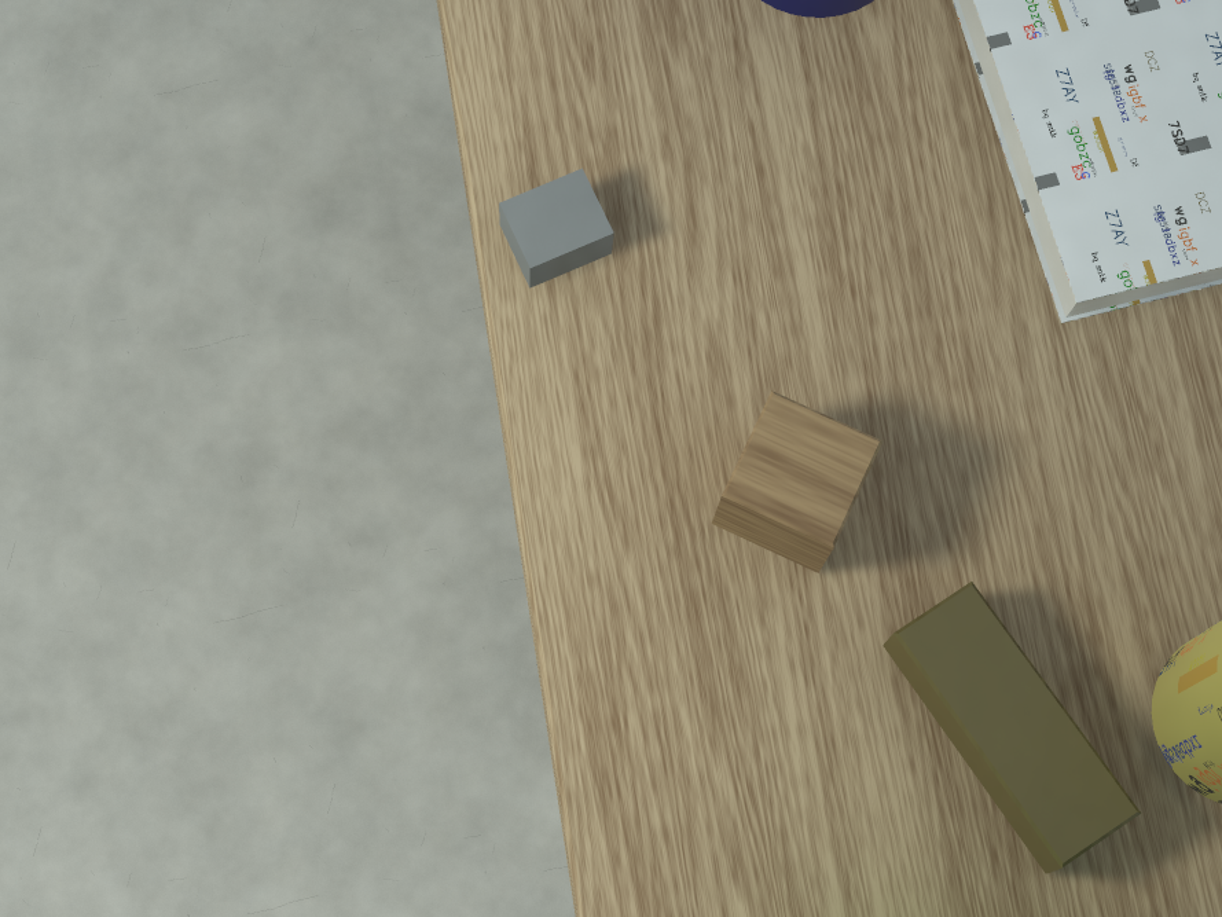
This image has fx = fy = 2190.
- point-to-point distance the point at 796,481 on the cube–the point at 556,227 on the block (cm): 13.5
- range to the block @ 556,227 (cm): 81.6
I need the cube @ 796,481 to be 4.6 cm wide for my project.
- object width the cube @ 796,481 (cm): 4.2
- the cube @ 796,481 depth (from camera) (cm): 76.8
